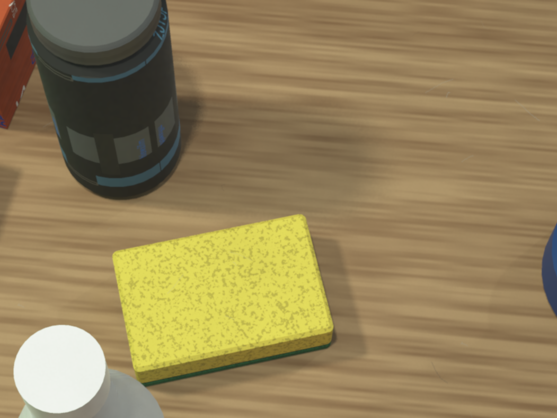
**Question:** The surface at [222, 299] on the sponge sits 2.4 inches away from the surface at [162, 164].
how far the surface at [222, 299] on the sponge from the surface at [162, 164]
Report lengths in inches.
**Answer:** 2.4

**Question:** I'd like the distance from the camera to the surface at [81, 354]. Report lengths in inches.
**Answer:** 13.2

